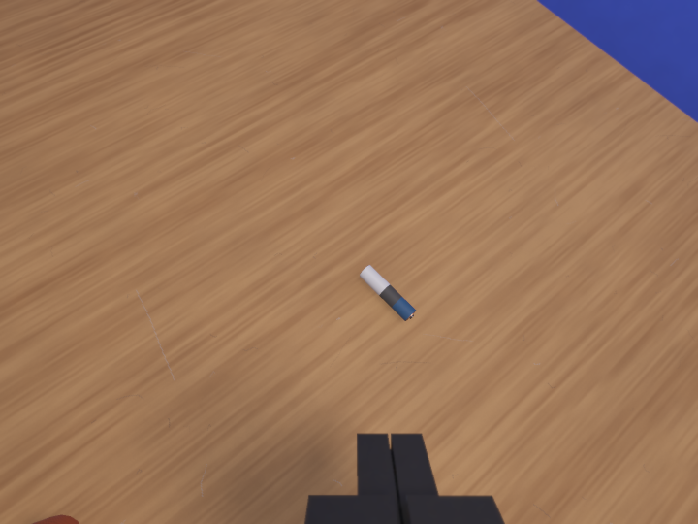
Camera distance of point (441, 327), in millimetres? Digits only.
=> 262
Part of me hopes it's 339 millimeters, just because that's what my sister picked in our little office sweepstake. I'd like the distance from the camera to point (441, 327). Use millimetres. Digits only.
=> 262
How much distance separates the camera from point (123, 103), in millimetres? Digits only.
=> 317
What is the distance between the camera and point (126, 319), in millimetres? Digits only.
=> 252
